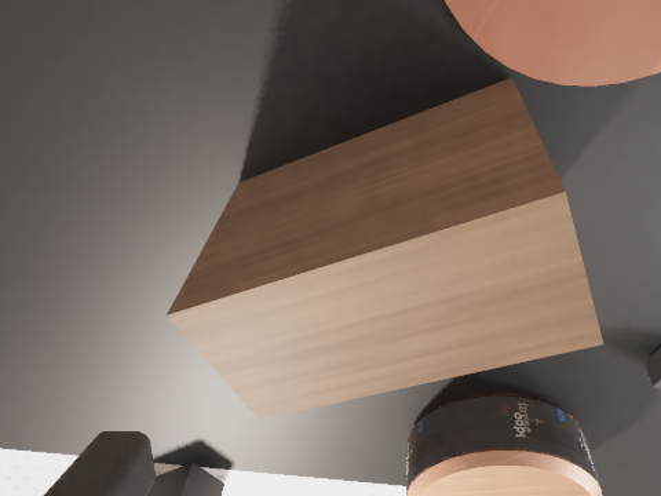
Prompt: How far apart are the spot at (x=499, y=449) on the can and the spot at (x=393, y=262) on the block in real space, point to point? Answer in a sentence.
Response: Taking depth into account, the spot at (x=499, y=449) on the can and the spot at (x=393, y=262) on the block are 5.2 inches apart.

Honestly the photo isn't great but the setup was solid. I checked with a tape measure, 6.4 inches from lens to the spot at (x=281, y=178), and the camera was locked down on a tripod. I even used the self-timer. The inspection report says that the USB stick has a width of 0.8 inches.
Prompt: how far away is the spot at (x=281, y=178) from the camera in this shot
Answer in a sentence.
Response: The spot at (x=281, y=178) sits 6.4 inches from the camera.

